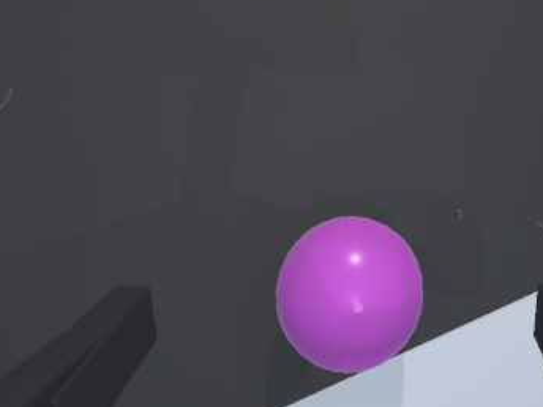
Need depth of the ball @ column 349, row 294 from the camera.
About 15.9 centimeters.
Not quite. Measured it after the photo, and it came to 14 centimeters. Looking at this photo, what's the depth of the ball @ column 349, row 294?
14 centimeters.
